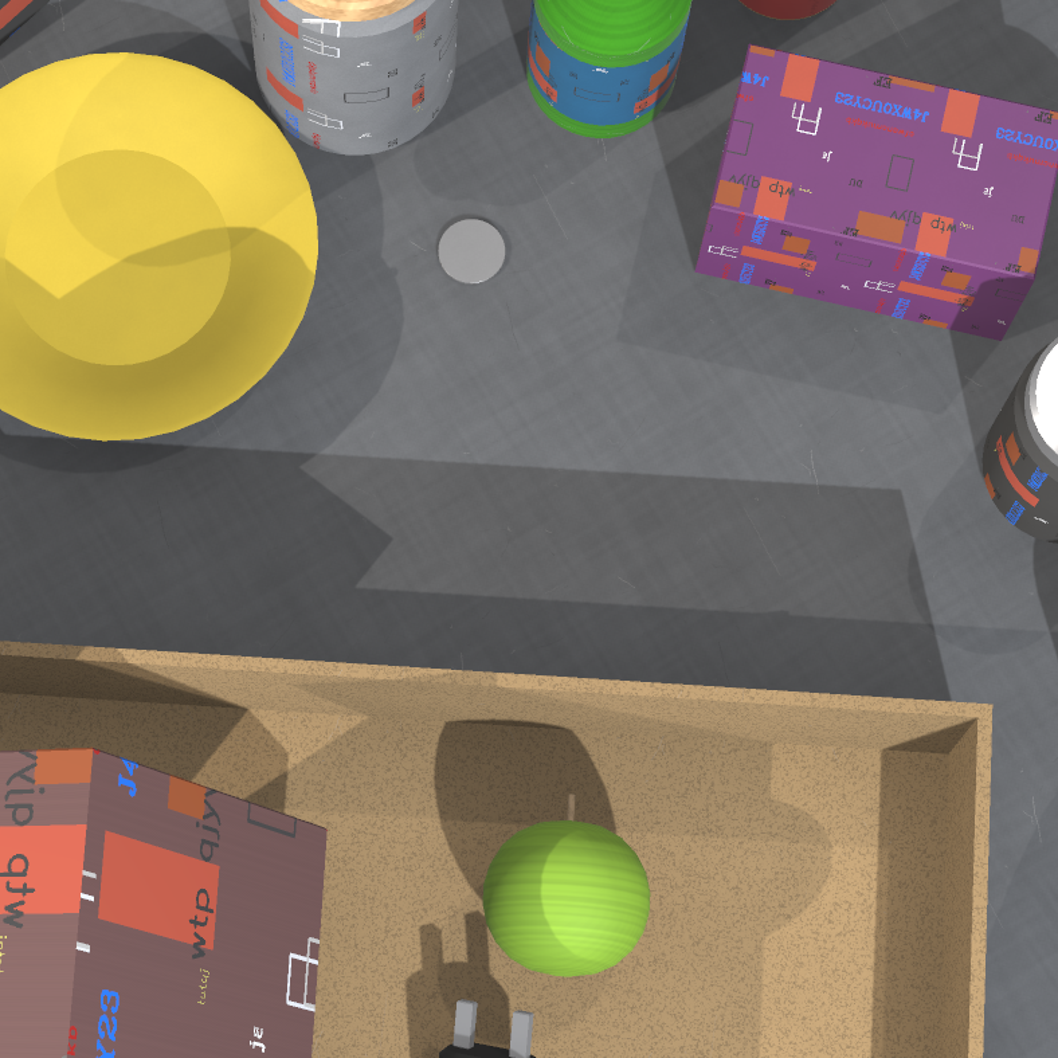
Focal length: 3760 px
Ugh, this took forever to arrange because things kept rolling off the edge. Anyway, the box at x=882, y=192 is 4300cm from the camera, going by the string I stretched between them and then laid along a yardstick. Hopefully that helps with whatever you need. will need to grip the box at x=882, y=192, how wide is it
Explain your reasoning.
4300cm can't be right, so I'll go by the picture.
Distance ≈ 136.8 cm
Edge pixels: (721, 157), (1045, 229)
Size in the image = sqrt((1045 - 721)^2 + (229 - 157)^2) = 332 px
Real size = distance * size in the image / focal length = 136.8 * 332 / 3760 = 12.1 cm
